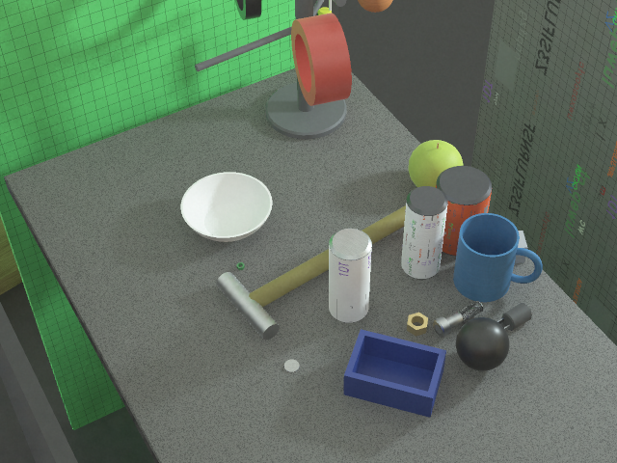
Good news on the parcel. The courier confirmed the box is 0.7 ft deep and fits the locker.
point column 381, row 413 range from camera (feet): 4.2
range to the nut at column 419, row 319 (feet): 4.5
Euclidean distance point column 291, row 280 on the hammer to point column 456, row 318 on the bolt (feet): 0.7
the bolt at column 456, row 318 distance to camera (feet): 4.4
